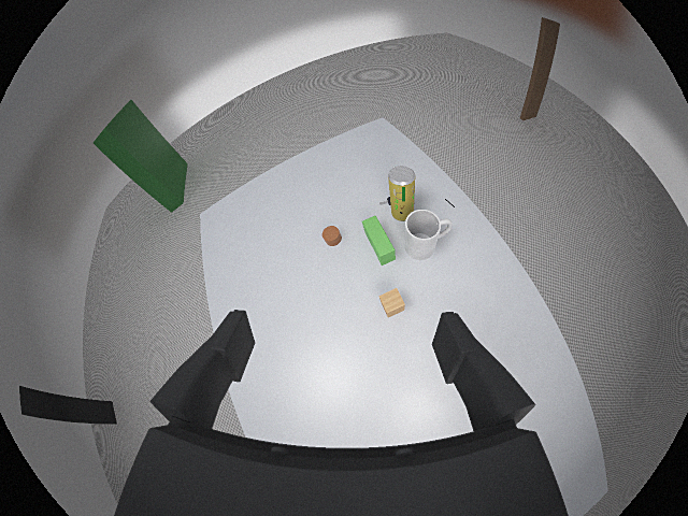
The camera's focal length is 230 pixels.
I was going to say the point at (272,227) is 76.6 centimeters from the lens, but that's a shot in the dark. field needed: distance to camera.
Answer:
60.8 centimeters
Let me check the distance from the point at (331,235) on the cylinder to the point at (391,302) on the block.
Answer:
20.7 centimeters
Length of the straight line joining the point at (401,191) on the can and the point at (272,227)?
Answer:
35.4 centimeters
